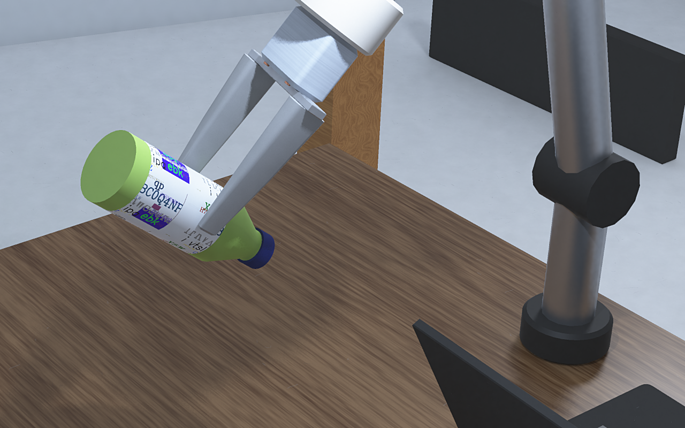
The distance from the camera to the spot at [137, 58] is 167.9 inches.
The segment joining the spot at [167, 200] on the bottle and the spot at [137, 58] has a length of 129.1 inches.
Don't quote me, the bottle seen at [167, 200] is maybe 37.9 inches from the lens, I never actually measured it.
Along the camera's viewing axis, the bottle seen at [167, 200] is 41.4 inches out.
